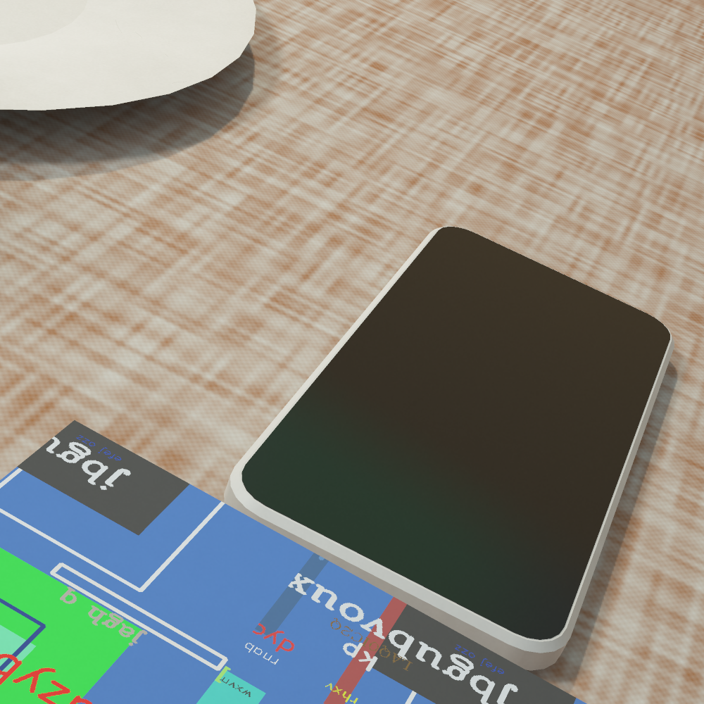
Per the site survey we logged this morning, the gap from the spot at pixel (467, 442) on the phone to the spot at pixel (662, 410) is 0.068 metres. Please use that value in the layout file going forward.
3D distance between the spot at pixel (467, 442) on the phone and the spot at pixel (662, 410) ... 0.068 metres.
